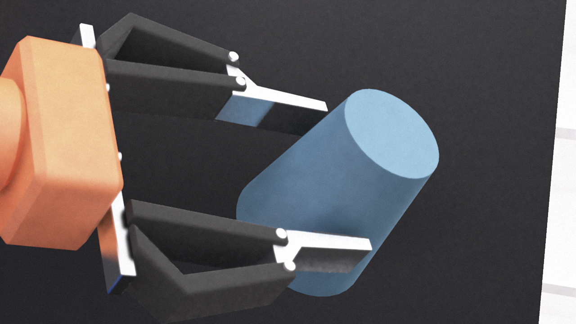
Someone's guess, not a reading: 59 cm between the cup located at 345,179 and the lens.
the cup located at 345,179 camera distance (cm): 46
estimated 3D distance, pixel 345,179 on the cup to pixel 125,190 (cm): 27
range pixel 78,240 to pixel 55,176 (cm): 4
